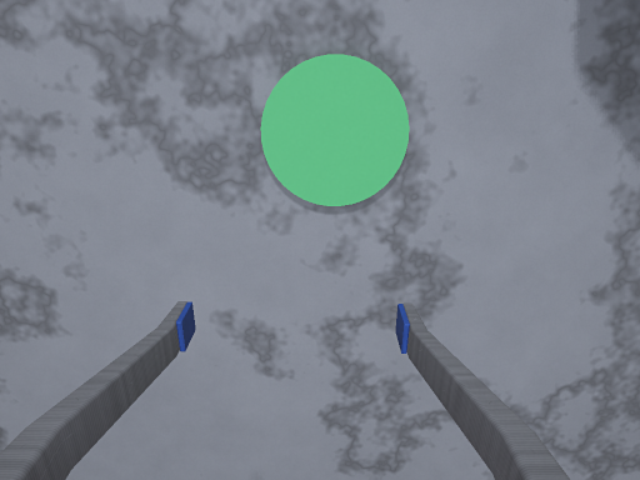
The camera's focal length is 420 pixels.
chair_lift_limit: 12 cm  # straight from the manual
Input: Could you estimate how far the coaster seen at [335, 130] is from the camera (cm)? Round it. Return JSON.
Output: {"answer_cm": 26}
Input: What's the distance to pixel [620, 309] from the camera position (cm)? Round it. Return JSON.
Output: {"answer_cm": 30}
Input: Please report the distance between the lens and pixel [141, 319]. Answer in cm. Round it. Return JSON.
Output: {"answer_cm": 31}
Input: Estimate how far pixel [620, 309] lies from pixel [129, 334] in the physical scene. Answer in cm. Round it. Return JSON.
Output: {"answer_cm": 36}
